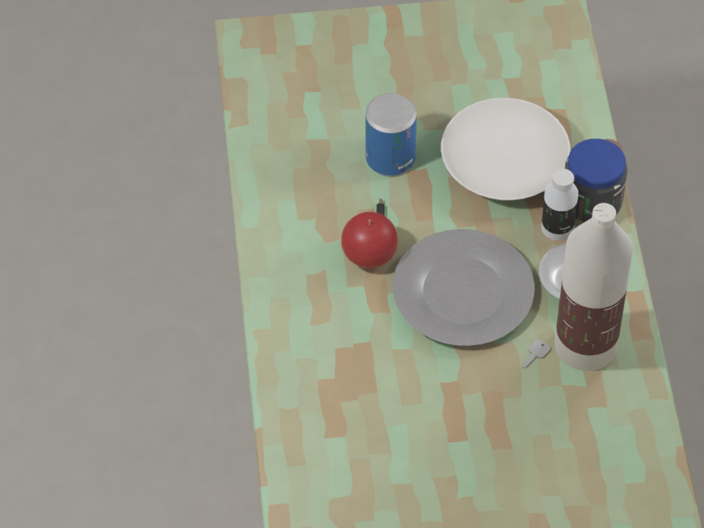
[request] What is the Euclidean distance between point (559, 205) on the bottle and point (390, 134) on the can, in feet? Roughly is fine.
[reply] 1 foot
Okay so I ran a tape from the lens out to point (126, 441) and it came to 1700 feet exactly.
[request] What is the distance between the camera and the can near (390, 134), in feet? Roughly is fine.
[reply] 11 feet
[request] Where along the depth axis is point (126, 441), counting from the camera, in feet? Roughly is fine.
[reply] Roughly 13 feet. The 1700 feet figure must have the wrong number or unit.
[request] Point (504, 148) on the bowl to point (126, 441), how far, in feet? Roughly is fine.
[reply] 3 feet
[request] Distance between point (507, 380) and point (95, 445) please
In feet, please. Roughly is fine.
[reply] 4 feet
